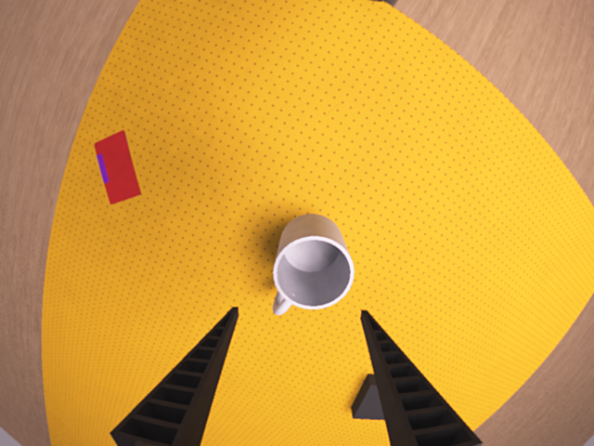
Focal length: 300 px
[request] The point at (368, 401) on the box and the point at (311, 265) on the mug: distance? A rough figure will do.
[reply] 24 cm
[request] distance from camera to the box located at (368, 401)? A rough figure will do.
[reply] 39 cm
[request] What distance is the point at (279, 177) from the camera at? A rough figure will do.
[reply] 33 cm
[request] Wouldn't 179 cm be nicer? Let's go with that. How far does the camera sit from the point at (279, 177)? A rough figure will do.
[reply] 33 cm
